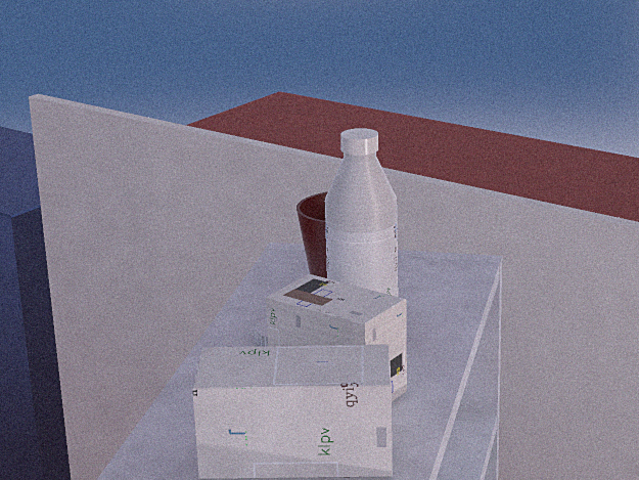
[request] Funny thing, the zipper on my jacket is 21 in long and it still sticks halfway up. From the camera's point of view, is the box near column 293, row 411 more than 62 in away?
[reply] no
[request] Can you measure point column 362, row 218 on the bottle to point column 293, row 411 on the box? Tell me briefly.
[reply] Around 8.4 in.
